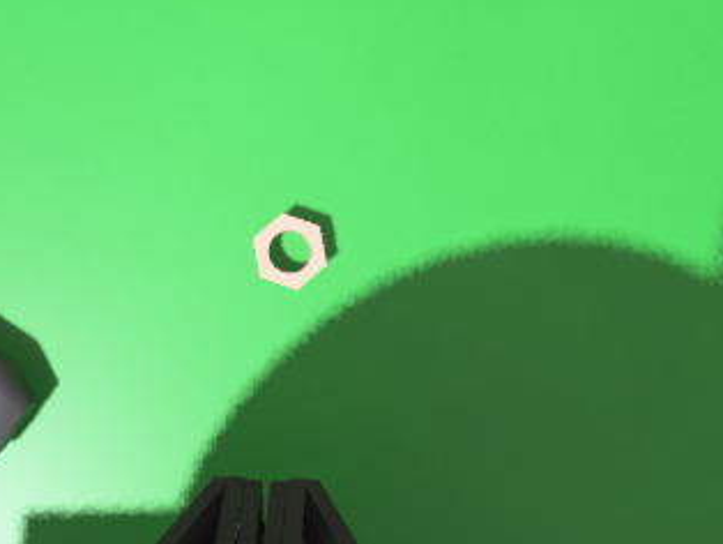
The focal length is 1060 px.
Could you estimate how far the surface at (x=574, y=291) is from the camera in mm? Somewhere near 160 mm.
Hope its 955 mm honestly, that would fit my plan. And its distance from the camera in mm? The depth is 160 mm.
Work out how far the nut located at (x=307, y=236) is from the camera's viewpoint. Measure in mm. It's roughly 151 mm from the lens.
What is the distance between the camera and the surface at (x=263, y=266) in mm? Estimated at 150 mm.
